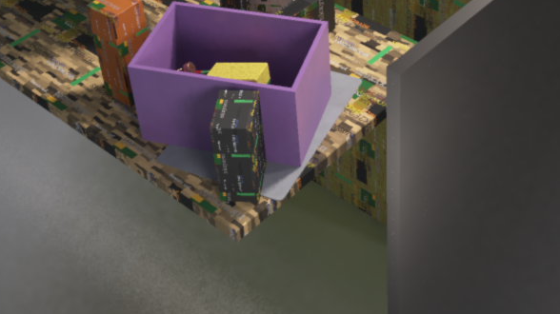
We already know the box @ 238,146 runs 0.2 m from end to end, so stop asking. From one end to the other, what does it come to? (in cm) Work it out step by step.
Physical size = 20.0 cm (from the question)
Answer: 20.0 cm
